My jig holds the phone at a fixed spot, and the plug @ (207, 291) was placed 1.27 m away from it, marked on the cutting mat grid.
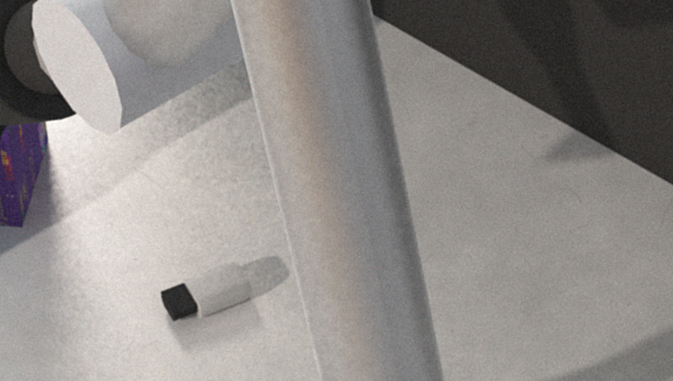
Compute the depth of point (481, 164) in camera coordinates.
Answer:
1.35 m
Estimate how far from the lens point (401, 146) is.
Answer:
1.36 m
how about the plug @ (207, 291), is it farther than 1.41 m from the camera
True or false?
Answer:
false
